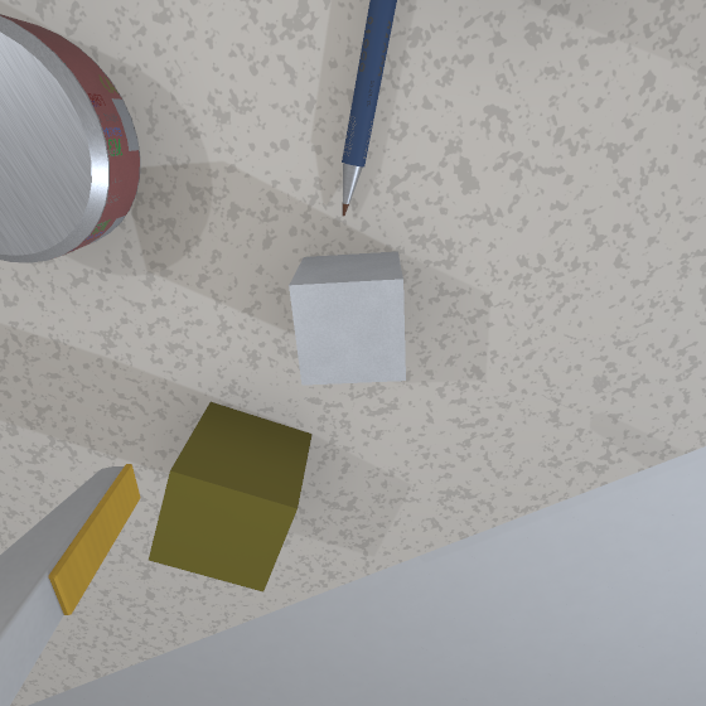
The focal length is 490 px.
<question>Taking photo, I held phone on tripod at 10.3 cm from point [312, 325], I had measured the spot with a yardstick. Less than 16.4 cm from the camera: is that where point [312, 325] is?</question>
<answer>Yes.</answer>
